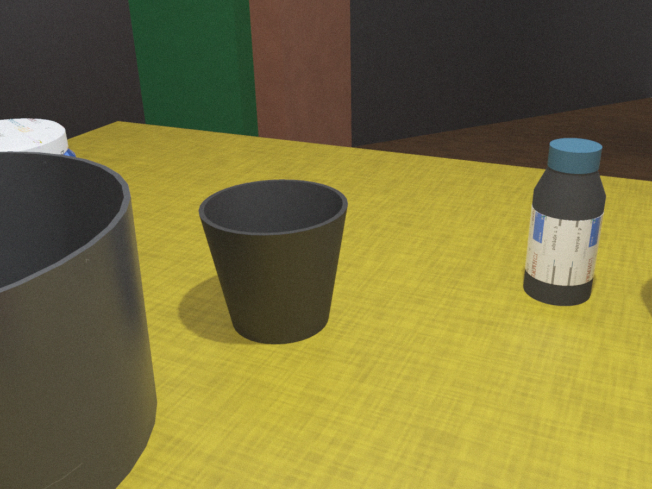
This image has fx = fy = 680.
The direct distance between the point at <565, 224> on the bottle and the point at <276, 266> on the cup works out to 17.8 centimeters.
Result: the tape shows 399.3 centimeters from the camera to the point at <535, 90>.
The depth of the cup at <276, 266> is 39.3 centimeters.
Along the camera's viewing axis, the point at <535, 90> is 399.3 centimeters out.
